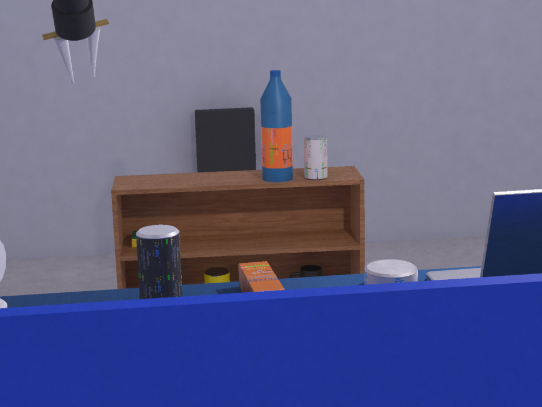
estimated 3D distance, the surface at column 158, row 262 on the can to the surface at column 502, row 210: 20.4 inches
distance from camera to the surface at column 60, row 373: 33.2 inches
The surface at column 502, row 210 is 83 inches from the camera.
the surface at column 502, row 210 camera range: 83 inches
